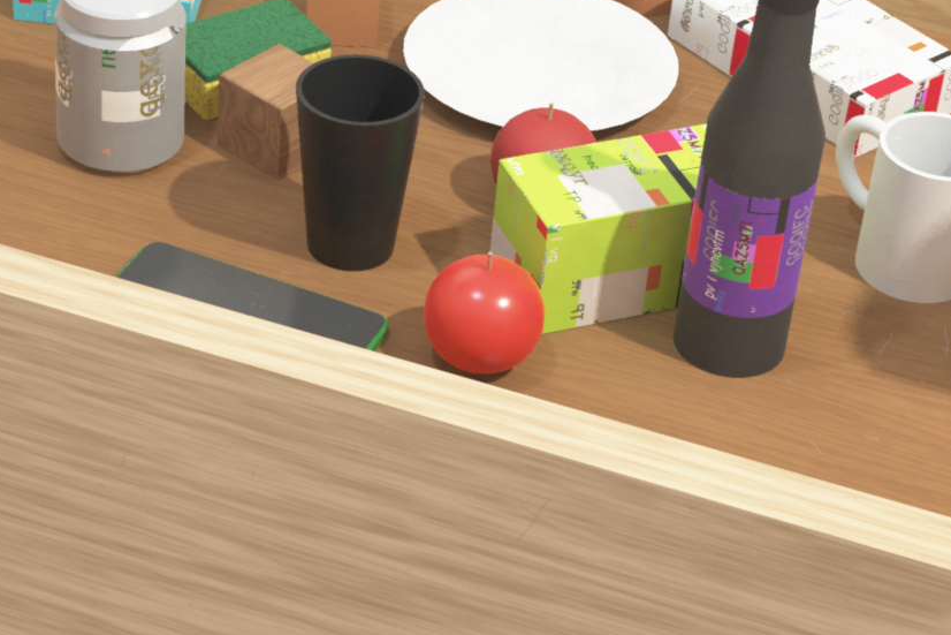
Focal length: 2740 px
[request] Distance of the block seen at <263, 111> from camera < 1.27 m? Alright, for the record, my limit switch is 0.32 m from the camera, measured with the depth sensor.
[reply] no
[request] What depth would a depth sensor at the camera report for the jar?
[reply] 1.5 m
